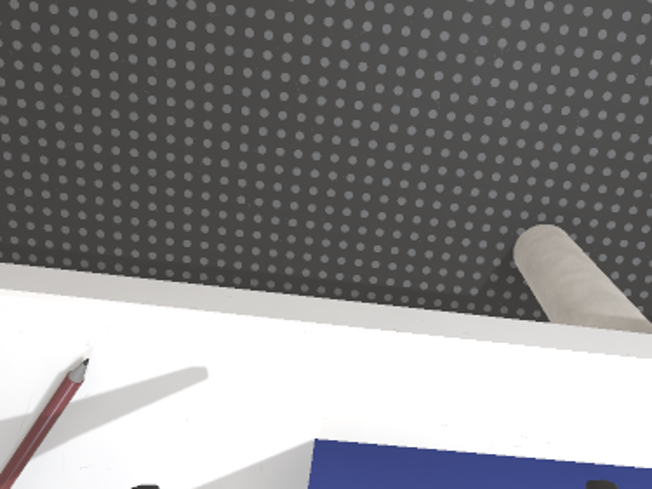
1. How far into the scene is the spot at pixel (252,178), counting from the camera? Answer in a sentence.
The depth is 88.4 centimeters.
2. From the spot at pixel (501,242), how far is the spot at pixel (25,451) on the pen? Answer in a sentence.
My estimate is 73.6 centimeters.
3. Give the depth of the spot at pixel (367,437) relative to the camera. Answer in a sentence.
The camera is 28.2 centimeters from the spot at pixel (367,437).
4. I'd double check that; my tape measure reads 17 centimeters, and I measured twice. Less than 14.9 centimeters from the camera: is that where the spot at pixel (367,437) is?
no
